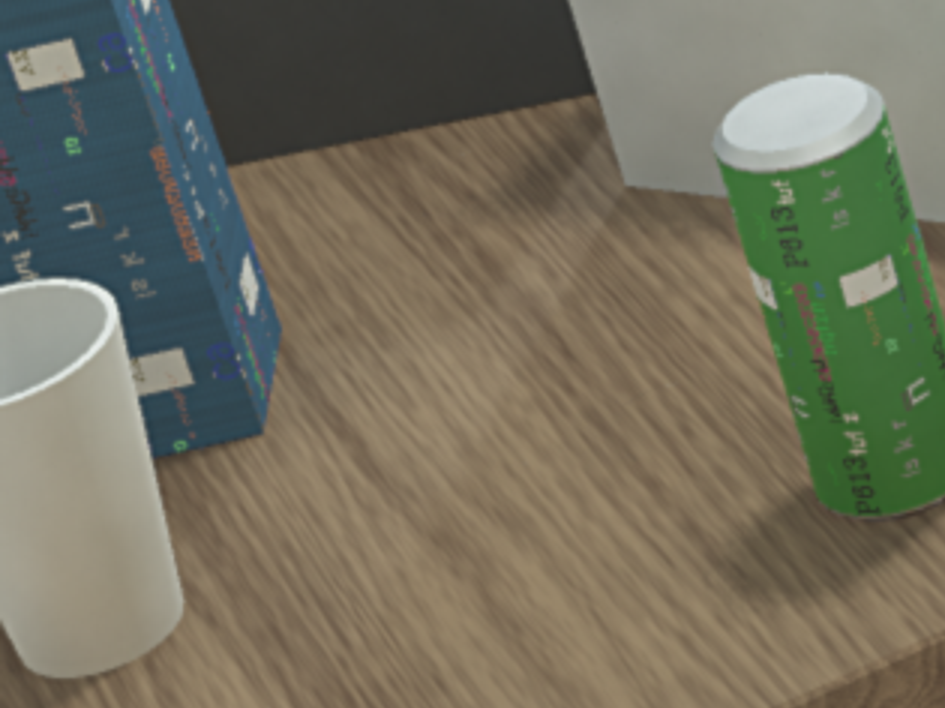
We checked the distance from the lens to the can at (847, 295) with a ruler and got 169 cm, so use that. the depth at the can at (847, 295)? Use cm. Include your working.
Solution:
Distance from the camera = 169.0 cm (given)
Answer: 169.0 cm
